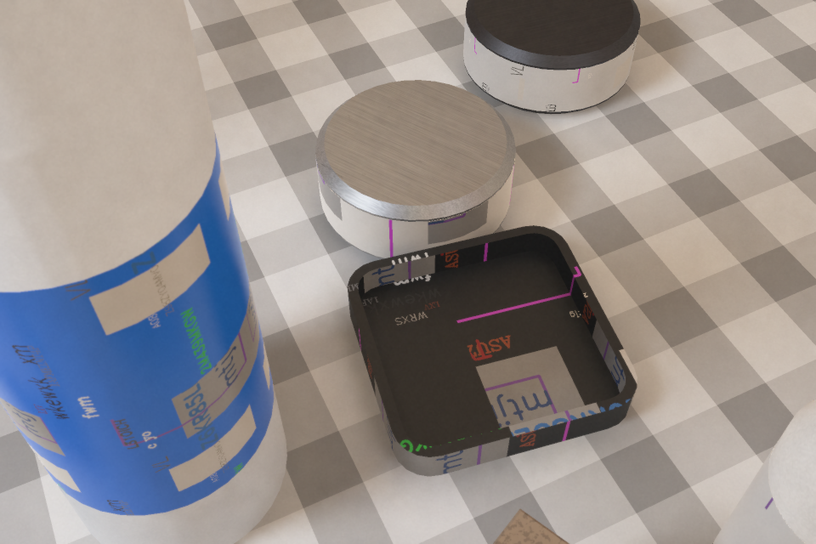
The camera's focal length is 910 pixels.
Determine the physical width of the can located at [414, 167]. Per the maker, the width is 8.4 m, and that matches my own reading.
Roughly 8.4 centimeters. The 8.4 m figure must have the wrong number or unit.
